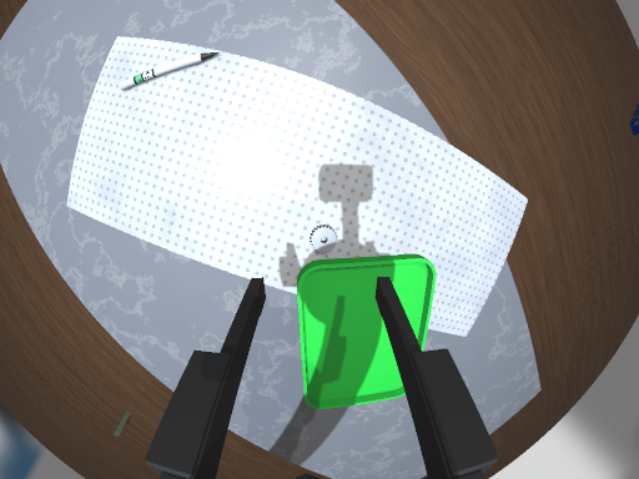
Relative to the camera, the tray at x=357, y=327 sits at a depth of 31.1 cm.
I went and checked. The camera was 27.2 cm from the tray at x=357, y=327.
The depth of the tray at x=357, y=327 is 27.2 cm.
